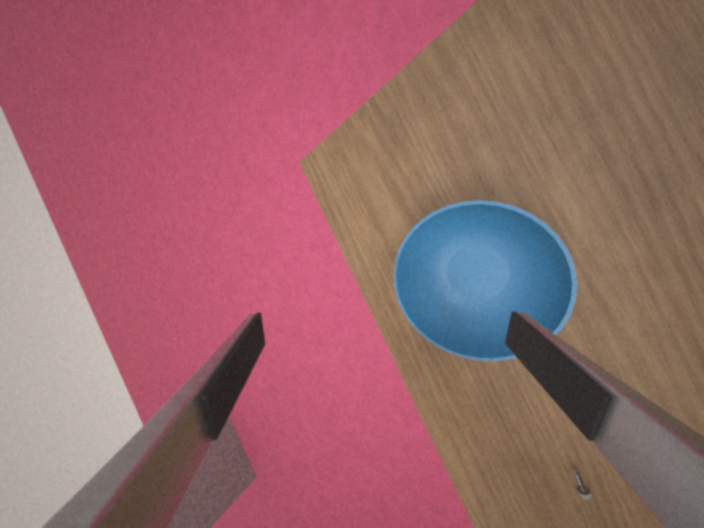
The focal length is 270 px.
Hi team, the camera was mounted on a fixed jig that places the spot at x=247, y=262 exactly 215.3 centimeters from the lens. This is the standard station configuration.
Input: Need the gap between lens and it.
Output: 215.3 centimeters
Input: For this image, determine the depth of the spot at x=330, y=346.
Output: 189.3 centimeters
